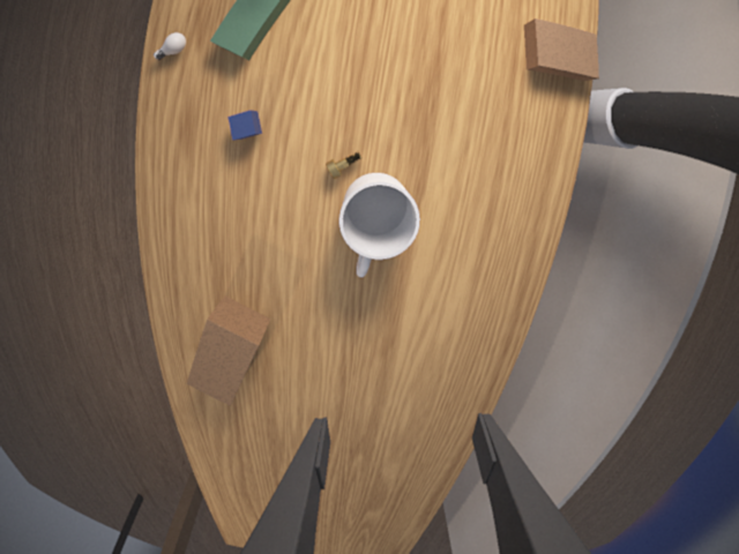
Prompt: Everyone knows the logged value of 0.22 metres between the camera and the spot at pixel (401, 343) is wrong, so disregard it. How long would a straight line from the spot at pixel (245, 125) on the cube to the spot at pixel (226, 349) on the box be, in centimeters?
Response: About 28.4 centimetres.

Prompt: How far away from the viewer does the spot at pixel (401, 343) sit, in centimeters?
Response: About 50.3 centimetres.

